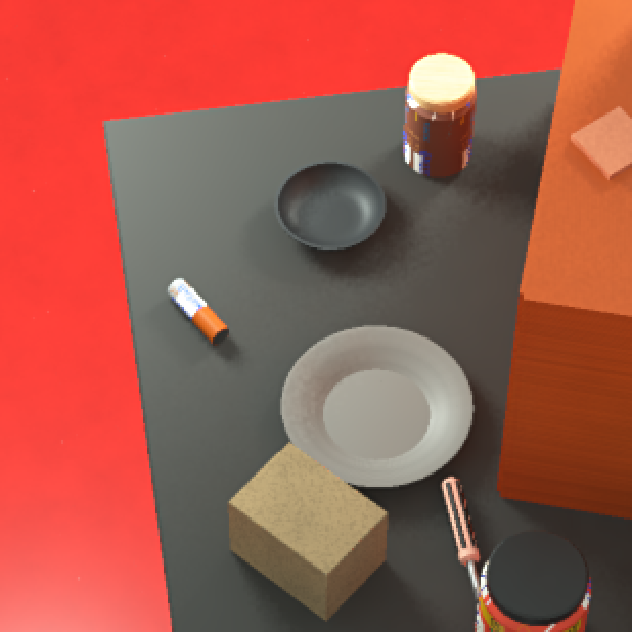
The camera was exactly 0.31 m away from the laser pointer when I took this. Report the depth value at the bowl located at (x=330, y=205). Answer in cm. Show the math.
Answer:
Physical size ≈ 9.5 cm
Edge pixels: (275, 205), (385, 205)
Apparent size = 385 − 275 = 110 px
Focal length ≈ 2810 px
Depth = focal length × physical size / apparent size = 2810 × 9.5 / 110 = 242.7 cm
